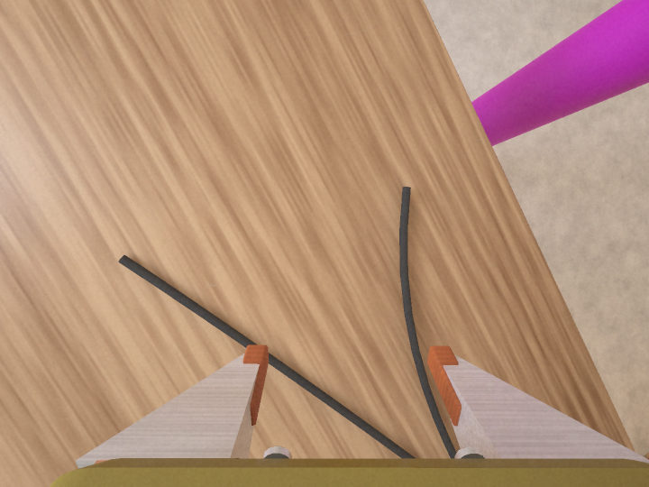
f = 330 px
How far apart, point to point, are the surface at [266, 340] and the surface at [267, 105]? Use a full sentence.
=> Measured point to point, the surface at [266, 340] and the surface at [267, 105] are 157 mm apart.
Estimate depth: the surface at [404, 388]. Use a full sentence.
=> Measured from the camera, the surface at [404, 388] is 238 mm away.
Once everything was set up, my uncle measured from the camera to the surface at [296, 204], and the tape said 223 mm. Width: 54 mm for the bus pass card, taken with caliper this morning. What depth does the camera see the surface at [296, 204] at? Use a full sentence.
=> In camera coordinates, the surface at [296, 204] has a depth of 223 mm.
